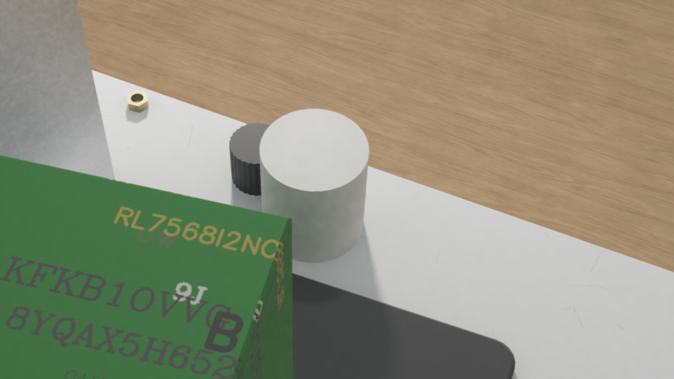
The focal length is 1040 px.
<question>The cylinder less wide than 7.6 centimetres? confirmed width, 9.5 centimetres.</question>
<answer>no</answer>
